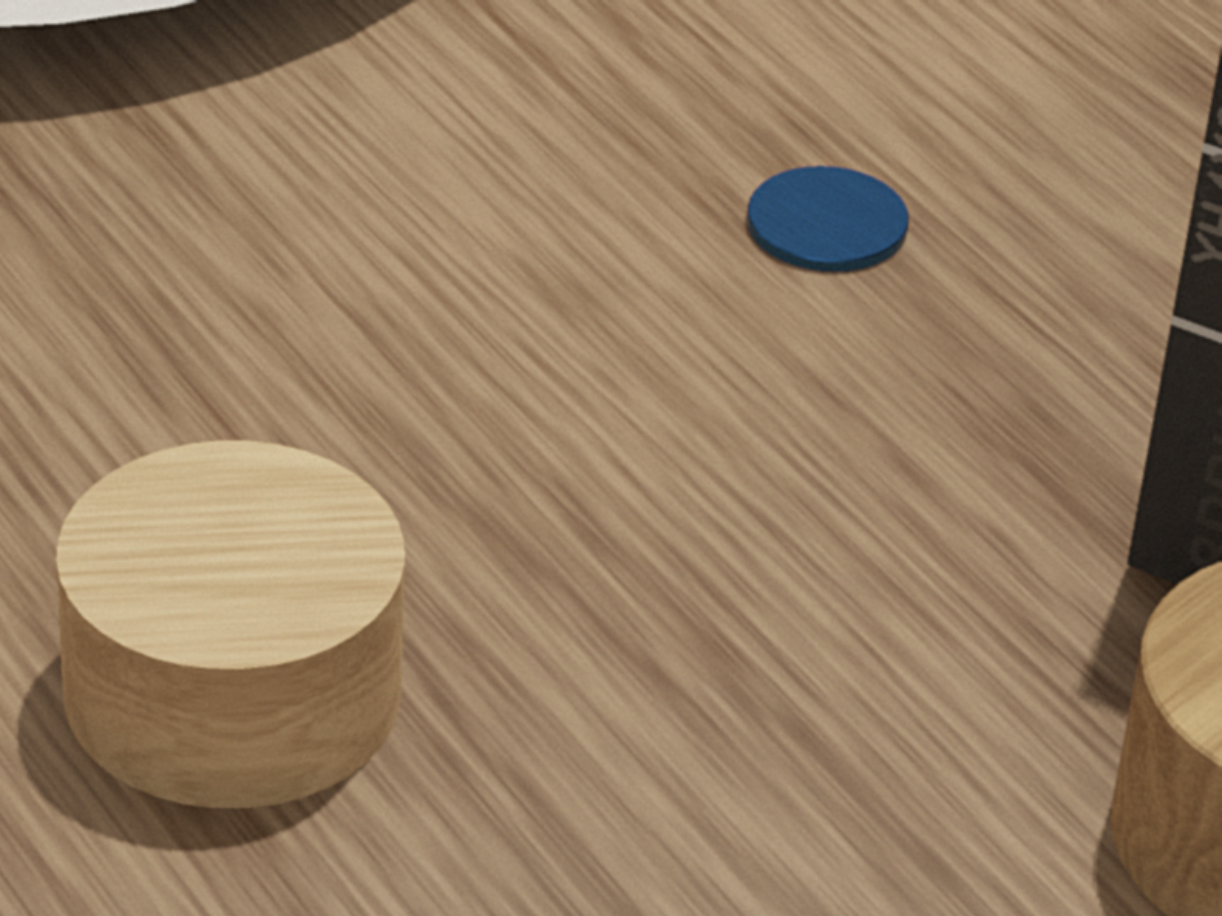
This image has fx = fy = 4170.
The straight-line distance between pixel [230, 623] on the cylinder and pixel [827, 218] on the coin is 12.7 centimetres.
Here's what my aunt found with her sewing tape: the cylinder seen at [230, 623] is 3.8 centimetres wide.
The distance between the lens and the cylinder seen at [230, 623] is 45.8 centimetres.
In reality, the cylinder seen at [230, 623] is 3.8 centimetres wide.
